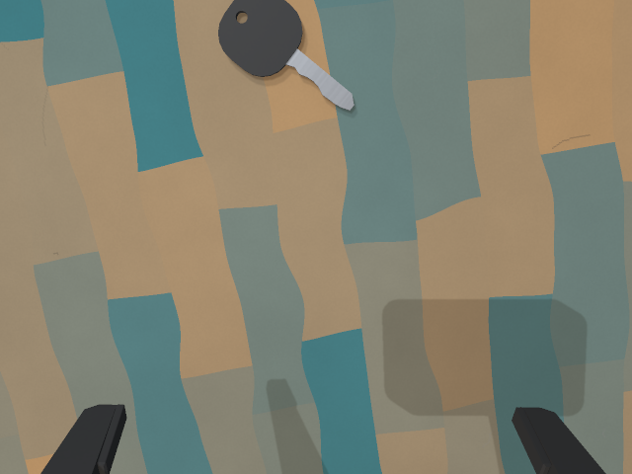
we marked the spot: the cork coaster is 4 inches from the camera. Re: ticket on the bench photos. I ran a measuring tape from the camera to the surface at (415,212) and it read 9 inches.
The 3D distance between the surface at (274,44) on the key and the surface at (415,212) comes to 4 inches.
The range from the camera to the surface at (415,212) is 9 inches.
